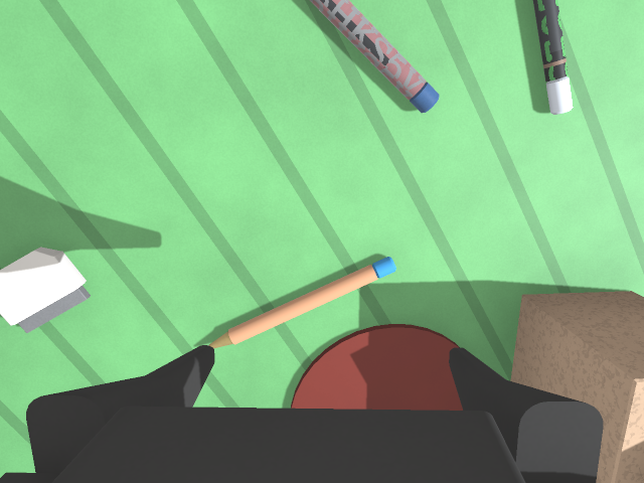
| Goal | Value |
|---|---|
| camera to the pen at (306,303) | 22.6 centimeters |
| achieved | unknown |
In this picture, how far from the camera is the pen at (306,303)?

20.2 centimeters.

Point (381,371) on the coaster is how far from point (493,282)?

7.2 centimeters.

